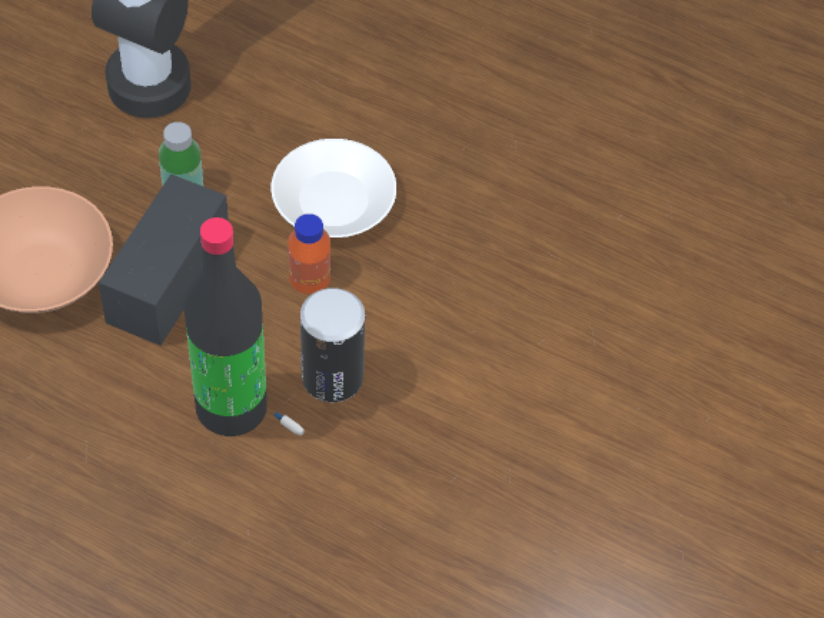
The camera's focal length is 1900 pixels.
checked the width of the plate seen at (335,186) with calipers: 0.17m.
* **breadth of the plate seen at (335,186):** 0.17m
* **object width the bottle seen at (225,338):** 0.09m
